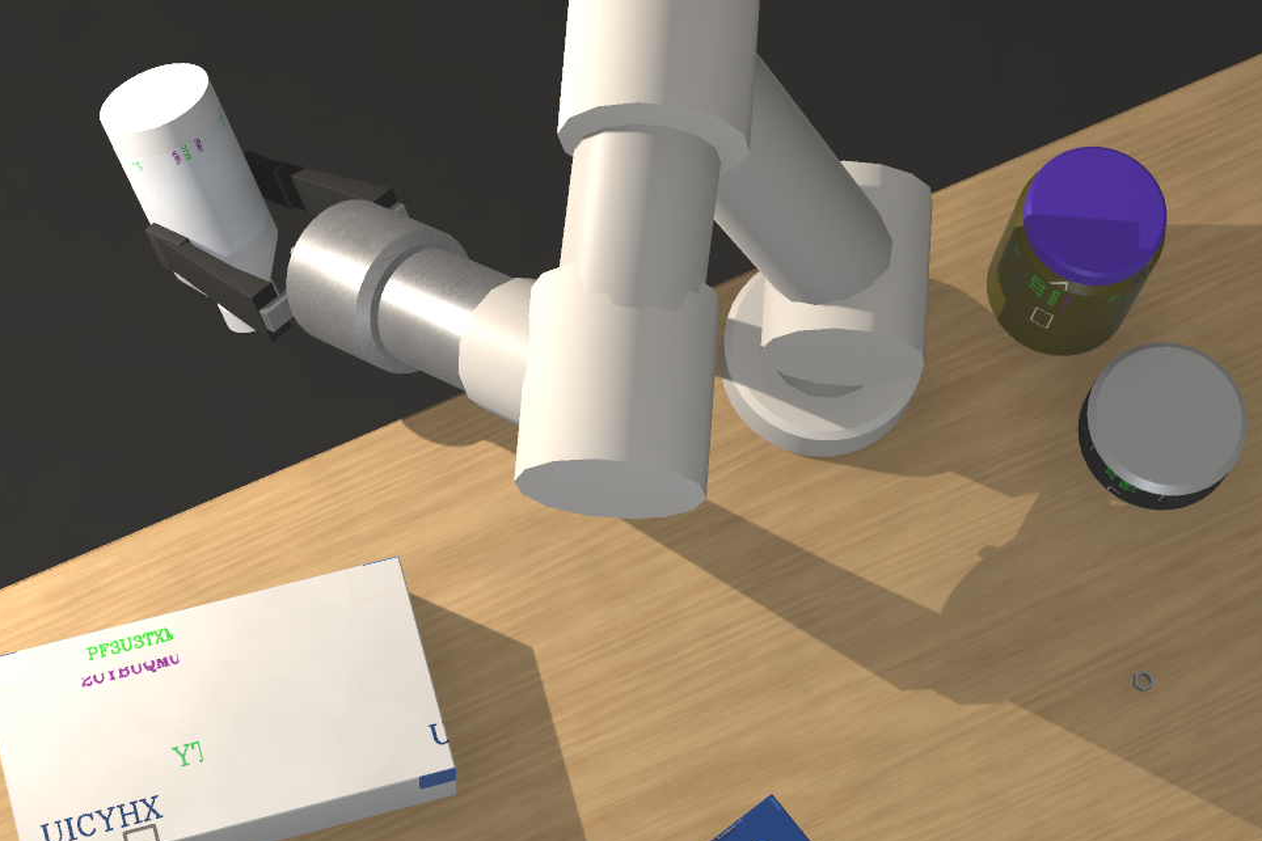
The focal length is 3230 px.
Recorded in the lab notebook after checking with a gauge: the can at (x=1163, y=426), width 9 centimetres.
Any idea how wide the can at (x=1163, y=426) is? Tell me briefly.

It's 9 centimetres, as stated.

